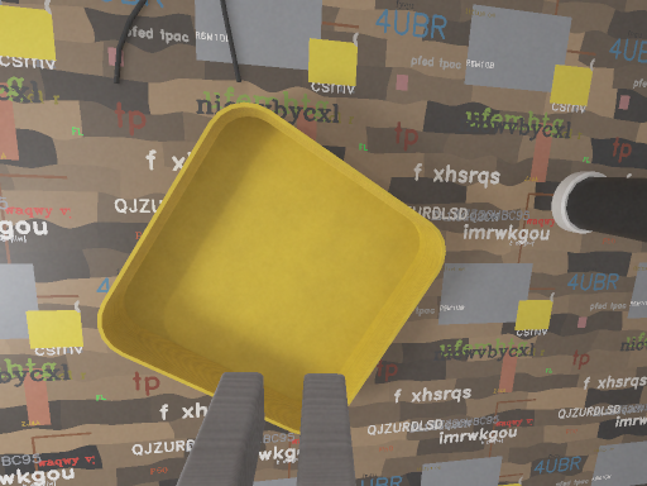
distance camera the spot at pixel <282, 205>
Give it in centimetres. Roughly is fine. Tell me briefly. About 46 cm.
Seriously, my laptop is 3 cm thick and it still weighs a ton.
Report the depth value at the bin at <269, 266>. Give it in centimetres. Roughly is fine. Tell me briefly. Roughly 47 cm from the viewpoint.
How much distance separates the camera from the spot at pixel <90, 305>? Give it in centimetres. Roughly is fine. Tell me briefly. Somewhere near 44 cm.
